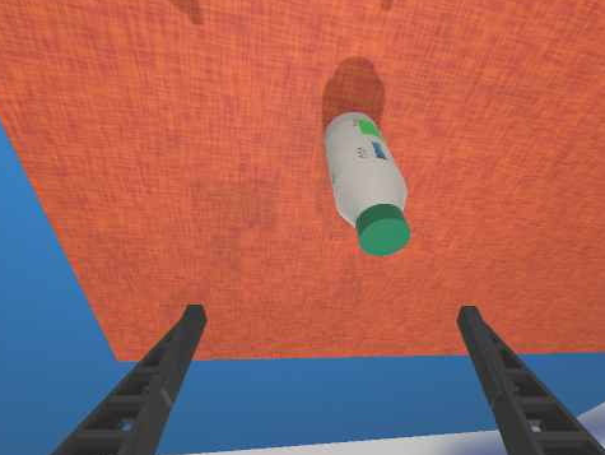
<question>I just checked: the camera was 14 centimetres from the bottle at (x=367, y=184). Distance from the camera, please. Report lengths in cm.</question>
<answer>14</answer>
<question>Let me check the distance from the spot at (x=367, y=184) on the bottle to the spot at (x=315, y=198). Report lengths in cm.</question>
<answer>9.6</answer>
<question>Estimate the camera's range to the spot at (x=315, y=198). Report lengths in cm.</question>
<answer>23.4</answer>
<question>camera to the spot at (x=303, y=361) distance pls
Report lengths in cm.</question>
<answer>187.9</answer>
